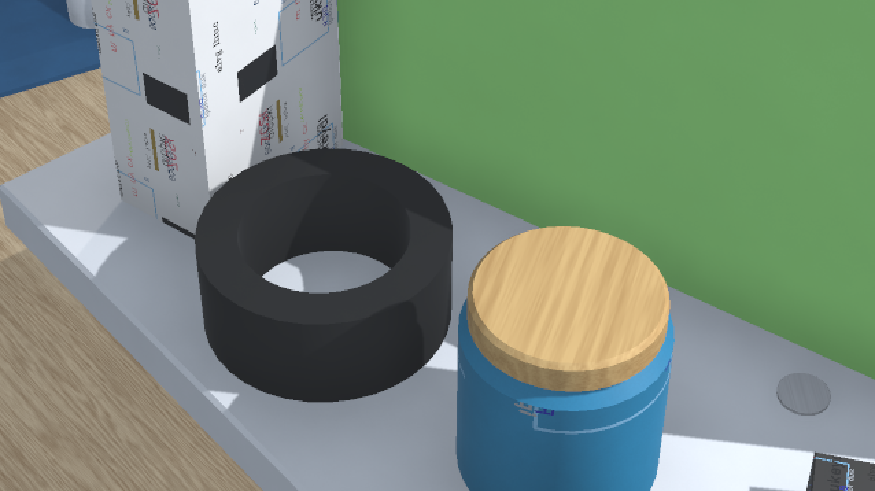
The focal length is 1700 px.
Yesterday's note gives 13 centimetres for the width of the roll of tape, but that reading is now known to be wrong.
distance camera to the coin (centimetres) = 74
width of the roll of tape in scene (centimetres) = 11
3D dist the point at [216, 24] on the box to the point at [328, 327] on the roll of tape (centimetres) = 14
